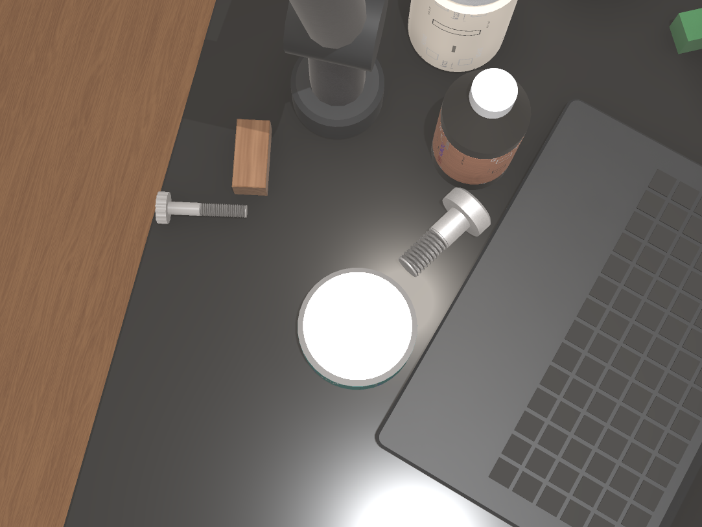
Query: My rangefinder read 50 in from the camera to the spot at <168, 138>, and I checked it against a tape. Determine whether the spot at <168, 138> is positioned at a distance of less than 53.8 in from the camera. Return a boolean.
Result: True
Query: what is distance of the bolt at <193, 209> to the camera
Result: 25.5 in.
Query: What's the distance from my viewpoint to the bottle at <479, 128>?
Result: 22.9 in.
